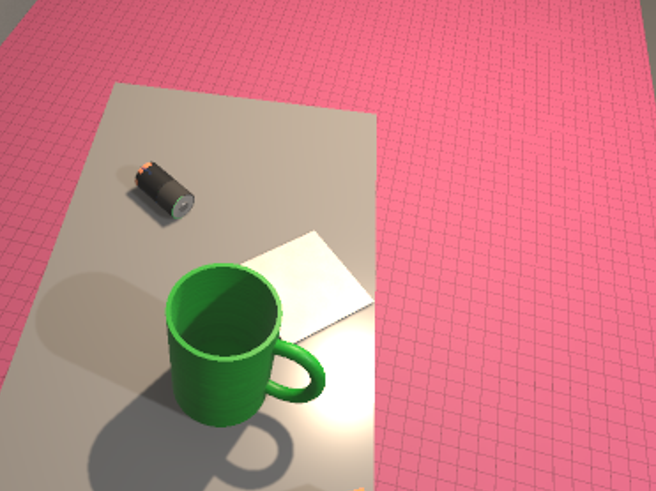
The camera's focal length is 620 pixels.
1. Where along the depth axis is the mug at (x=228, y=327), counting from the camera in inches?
Roughly 17.3 in.
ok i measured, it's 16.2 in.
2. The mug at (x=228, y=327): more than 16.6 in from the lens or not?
no
